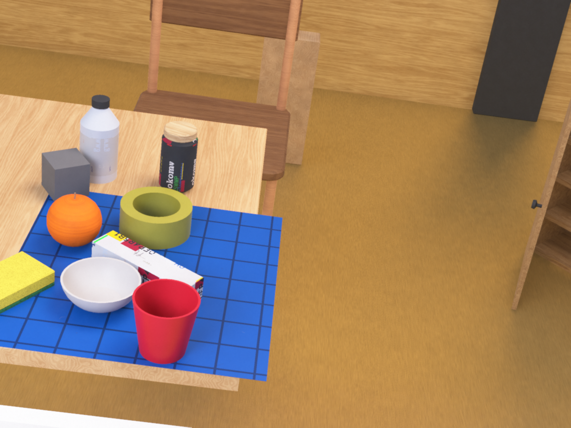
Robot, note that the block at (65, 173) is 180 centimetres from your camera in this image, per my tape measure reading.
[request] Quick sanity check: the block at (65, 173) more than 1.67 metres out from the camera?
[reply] Yes
